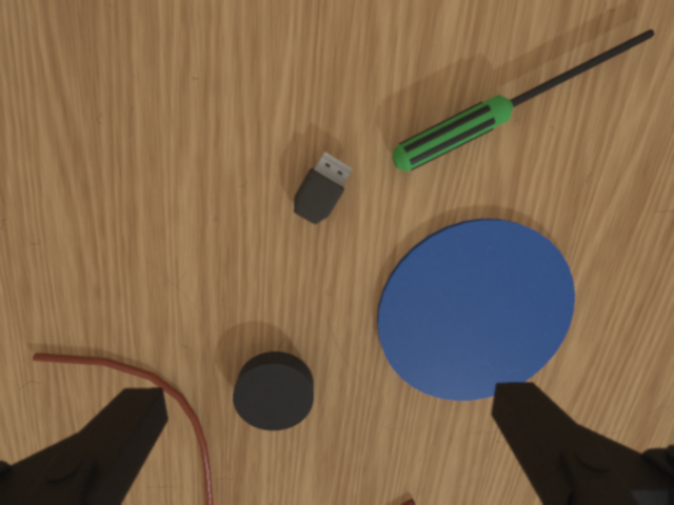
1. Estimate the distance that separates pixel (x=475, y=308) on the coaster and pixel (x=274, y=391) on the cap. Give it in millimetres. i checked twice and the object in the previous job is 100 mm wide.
around 110 mm
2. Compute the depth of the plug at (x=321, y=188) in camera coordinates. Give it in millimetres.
around 157 mm
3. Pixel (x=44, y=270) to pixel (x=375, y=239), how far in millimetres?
around 155 mm
